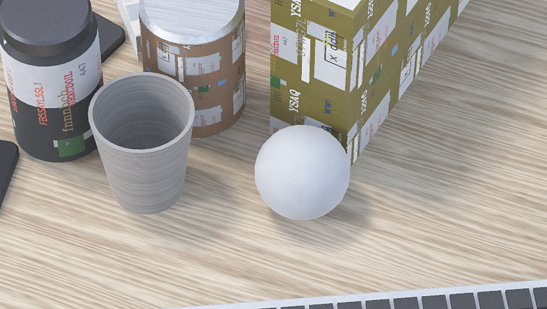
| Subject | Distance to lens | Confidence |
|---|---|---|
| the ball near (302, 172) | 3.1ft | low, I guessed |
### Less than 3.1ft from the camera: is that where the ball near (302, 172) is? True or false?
False.

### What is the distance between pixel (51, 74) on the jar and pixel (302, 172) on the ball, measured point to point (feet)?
0.6ft.

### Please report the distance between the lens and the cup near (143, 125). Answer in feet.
4.2ft.

